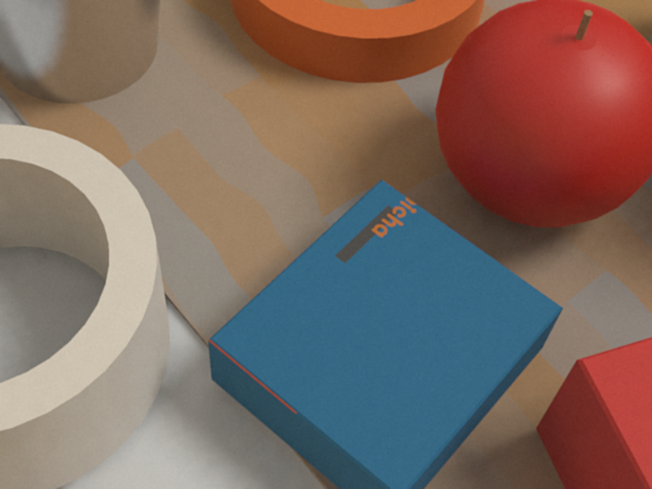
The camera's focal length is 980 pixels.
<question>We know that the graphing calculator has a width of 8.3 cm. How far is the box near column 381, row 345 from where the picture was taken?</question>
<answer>28.8 cm</answer>
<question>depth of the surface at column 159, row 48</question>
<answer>38.6 cm</answer>
